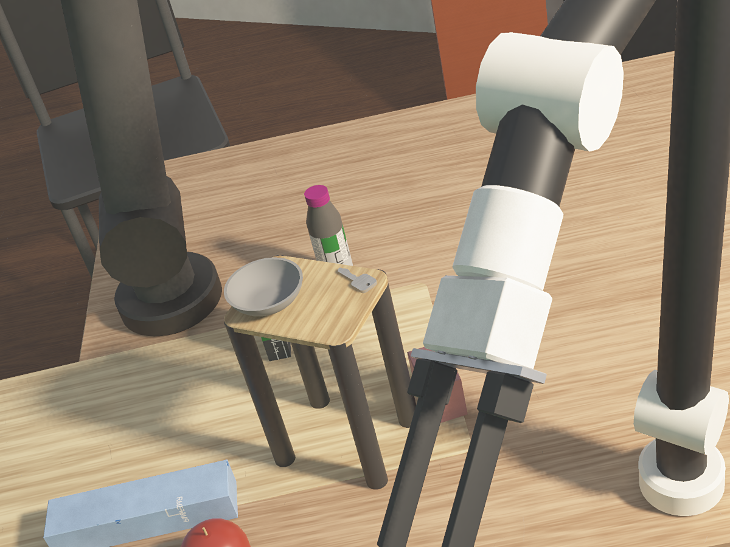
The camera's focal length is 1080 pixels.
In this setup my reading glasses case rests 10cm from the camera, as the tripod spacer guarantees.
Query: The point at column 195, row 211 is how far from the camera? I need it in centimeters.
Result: 162.1
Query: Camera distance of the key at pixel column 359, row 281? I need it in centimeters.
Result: 107.6
